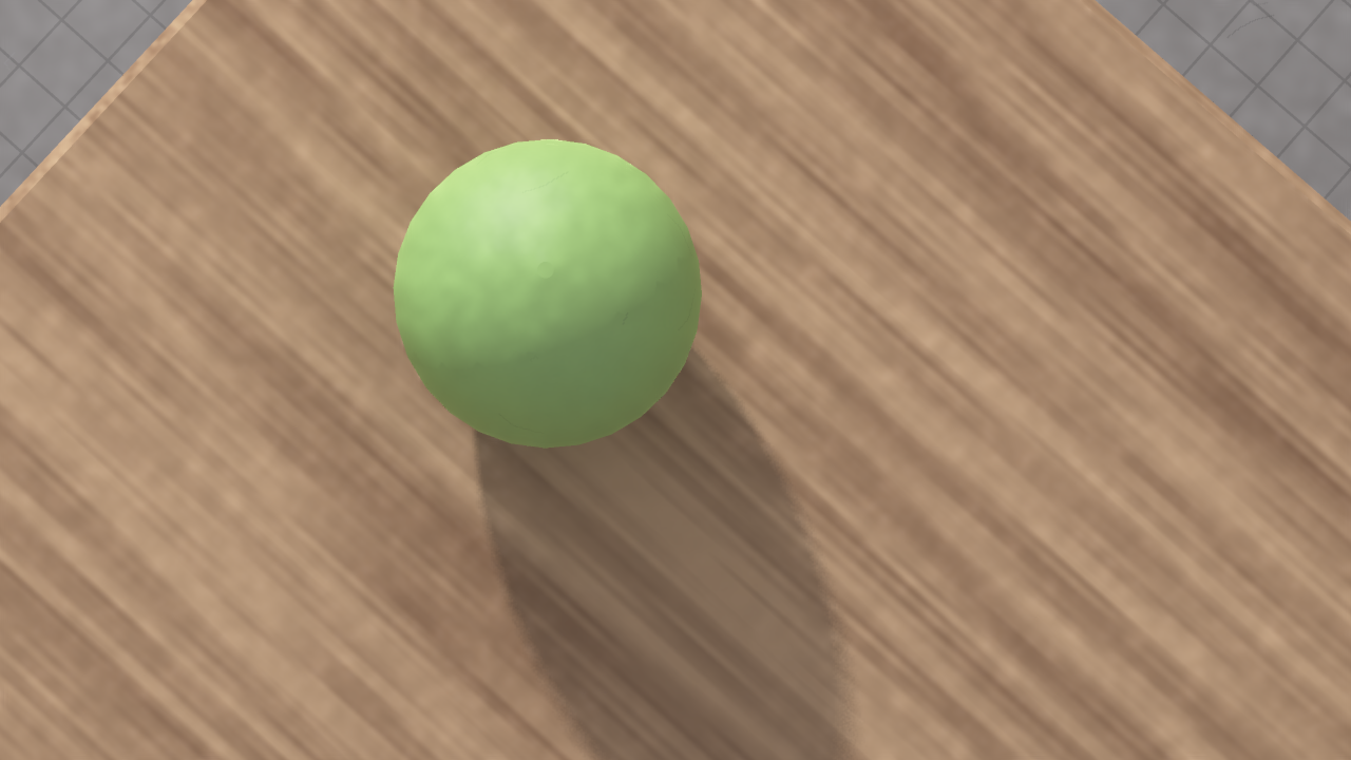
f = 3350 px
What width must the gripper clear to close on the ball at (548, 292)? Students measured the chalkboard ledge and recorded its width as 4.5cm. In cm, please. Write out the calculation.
Distance from the camera ≈ 42.6 cm
Edge pixels: (396, 273), (698, 313)
Size in pixels = √((698 − 396)² + (313 − 273)²) = 305 px
Physical size = distance from the camera × size in pixels / focal length = 42.6 × 305 / 3350 = 3.9 cm
